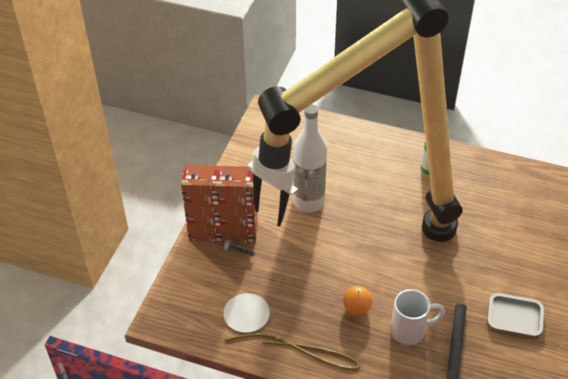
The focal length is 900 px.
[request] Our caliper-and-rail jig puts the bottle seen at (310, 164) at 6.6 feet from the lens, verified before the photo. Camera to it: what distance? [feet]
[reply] 6.6 feet
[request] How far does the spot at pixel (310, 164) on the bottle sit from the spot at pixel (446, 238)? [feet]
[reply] 1.2 feet
